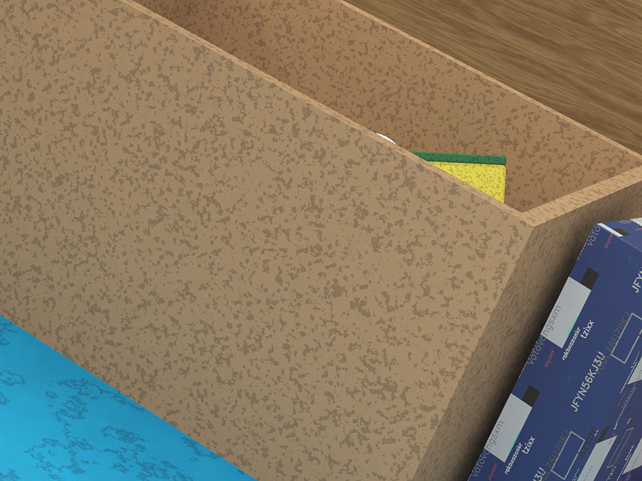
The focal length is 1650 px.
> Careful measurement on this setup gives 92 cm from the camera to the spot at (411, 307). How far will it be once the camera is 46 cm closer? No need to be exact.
46 cm
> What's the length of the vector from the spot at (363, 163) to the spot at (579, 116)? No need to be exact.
About 361 cm
